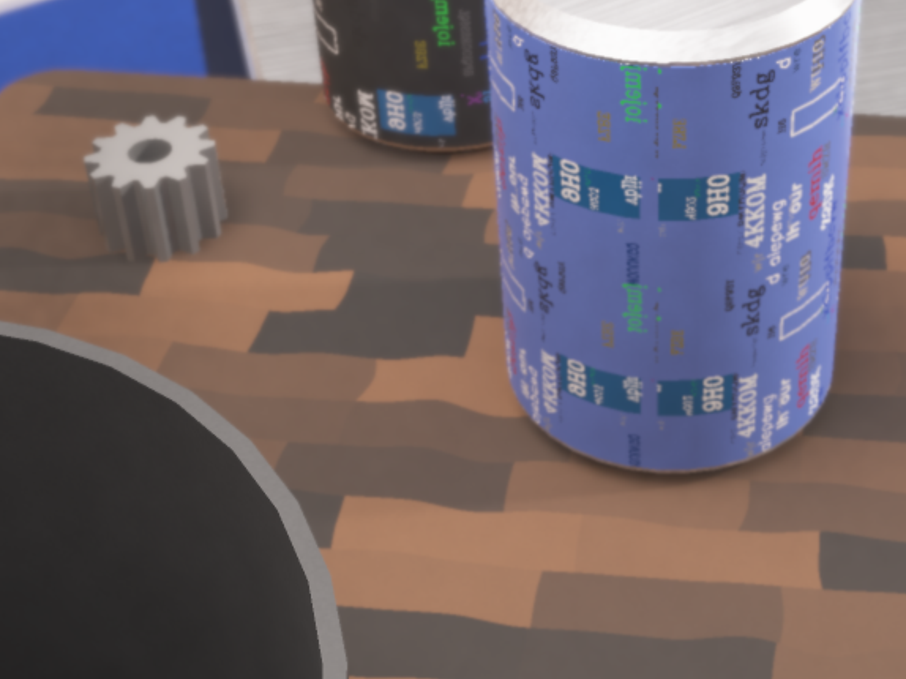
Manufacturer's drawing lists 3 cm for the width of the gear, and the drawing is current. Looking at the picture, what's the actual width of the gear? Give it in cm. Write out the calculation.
Actual span ~ 3.0 cm (your figure)
So the width is 3.0 cm.
